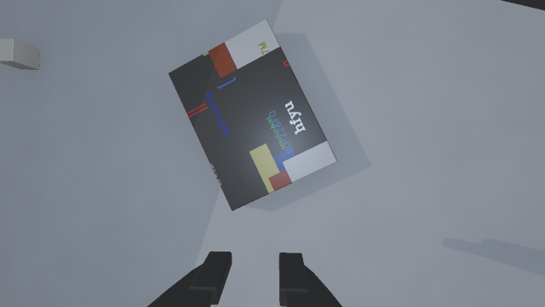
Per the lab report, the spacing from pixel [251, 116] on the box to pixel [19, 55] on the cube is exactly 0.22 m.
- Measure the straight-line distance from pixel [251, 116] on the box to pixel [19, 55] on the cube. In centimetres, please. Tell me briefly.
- It comes to 22 centimeters.
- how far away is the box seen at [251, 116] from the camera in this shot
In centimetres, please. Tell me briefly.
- It's 15.9 centimeters away.
